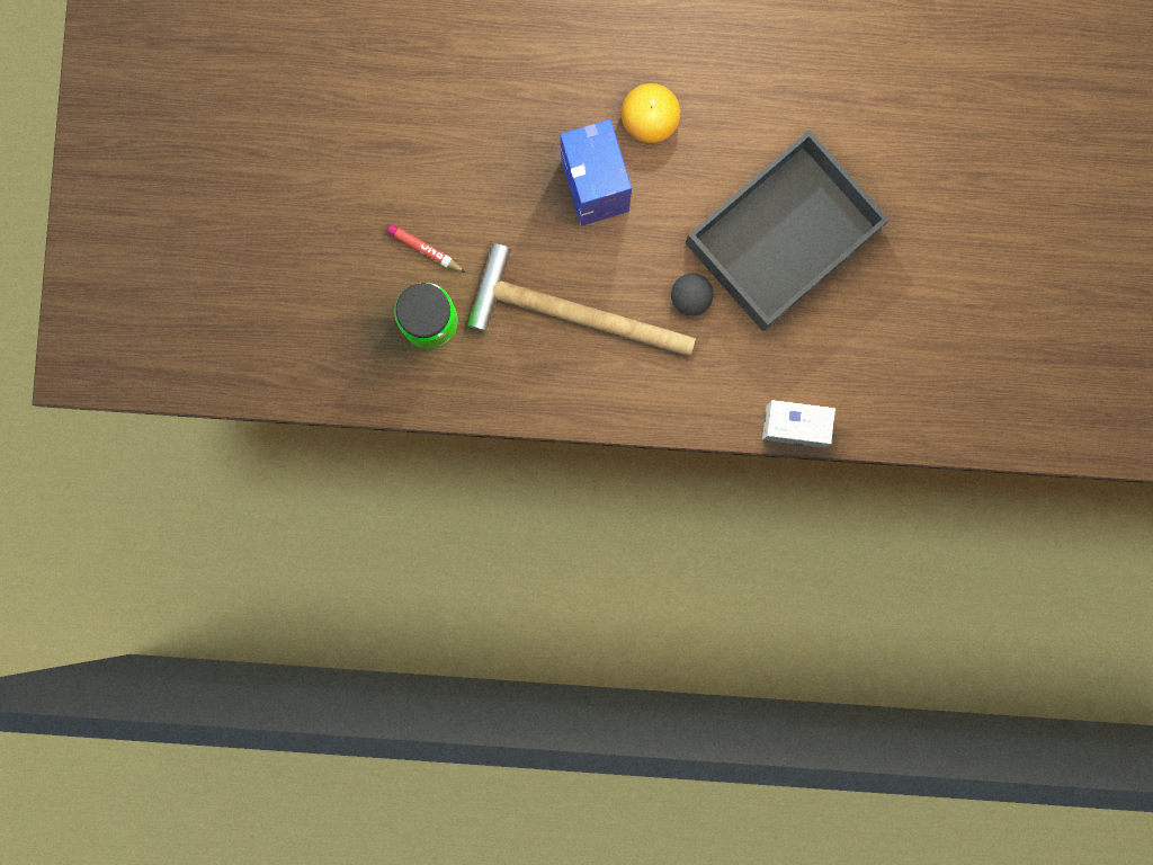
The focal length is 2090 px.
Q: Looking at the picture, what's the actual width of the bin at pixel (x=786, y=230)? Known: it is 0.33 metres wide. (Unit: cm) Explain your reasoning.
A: Real span = 33.0 cm (as stated)
There's nothing to calculate: the width is 33.0 cm.
